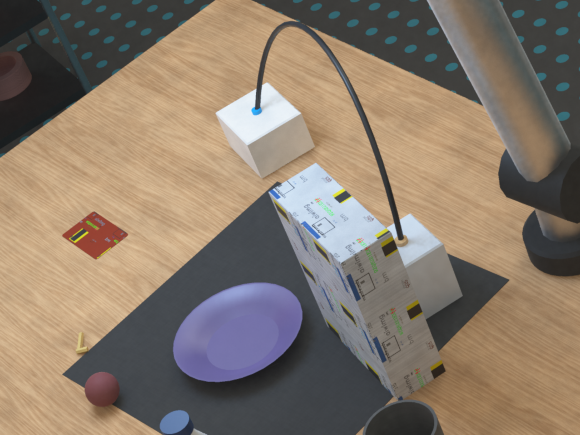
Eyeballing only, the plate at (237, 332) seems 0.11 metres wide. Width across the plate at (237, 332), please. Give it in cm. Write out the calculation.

Distance from the camera ≈ 216.9 cm
Edge pixels: (176, 362), (298, 301)
Size in the image = √((298 − 176)² + (362 − 301)²) = 136 px
Focal length ≈ 1890 px
True size = distance from the camera × size in the image ÷ focal length = 216.9 × 136 ÷ 1890 = 15.6 cm
